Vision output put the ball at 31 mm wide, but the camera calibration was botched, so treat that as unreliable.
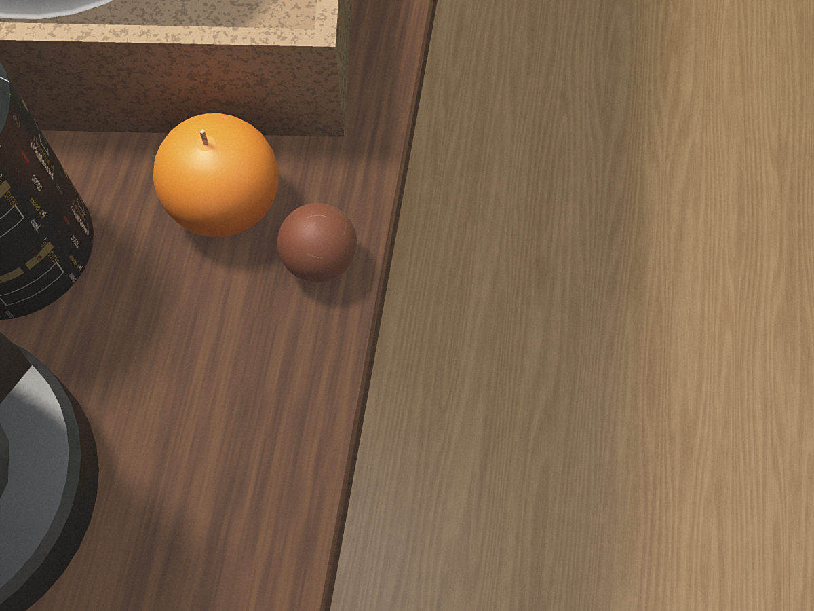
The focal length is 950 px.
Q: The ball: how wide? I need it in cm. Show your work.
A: Distance from the camera ≈ 46.4 cm
Opposite edges: (277, 243), (357, 243)
Size in the image = 357 − 277 = 80 px
Physical size = distance from the camera × size in the image ÷ focal length = 46.4 × 80 ÷ 950 = 3.9 cm
